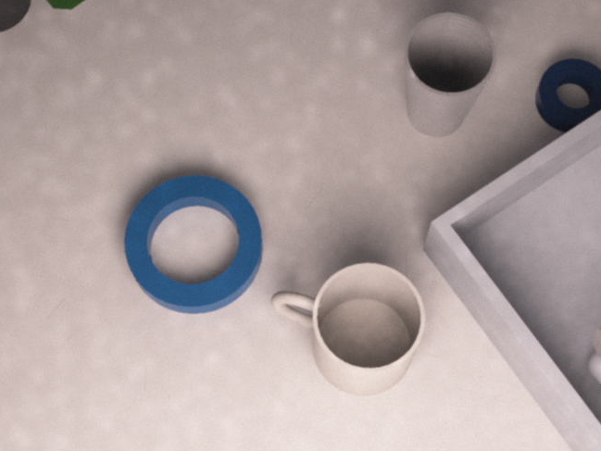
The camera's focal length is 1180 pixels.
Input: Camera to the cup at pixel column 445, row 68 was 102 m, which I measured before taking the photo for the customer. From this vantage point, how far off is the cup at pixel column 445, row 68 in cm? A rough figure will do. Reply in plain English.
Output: I think there's been a mix-up: it looks like 102 centimeters, not 102 m.
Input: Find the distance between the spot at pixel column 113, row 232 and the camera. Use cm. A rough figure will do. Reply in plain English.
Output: The camera is 101 centimeters from the spot at pixel column 113, row 232.
